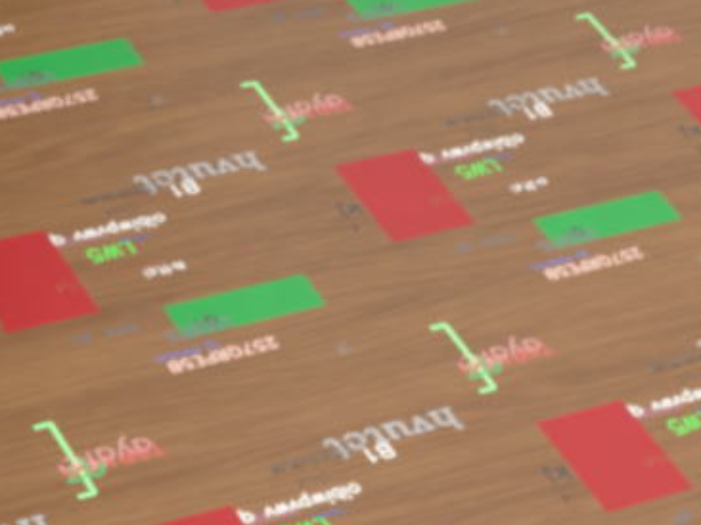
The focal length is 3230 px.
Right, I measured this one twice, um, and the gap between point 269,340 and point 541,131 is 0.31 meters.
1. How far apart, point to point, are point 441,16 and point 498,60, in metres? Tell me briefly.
0.06 meters
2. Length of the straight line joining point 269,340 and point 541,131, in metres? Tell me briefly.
From what you told me, 0.31 meters.
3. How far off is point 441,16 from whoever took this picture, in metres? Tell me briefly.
It's 2.32 meters away.
